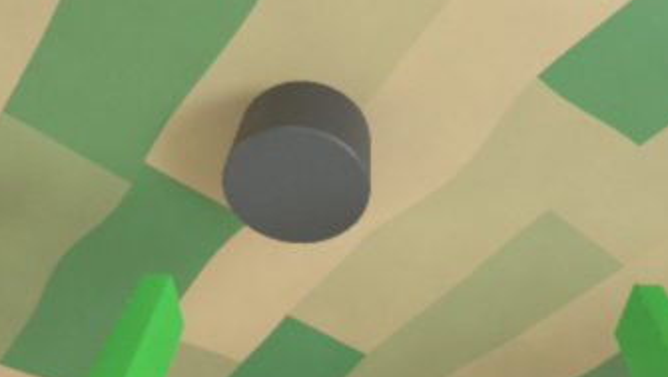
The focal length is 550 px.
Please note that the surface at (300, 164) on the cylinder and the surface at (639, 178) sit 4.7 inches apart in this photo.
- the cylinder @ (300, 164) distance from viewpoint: 6.1 inches.
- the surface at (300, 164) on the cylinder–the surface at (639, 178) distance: 4.7 inches.
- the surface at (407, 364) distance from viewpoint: 10 inches.
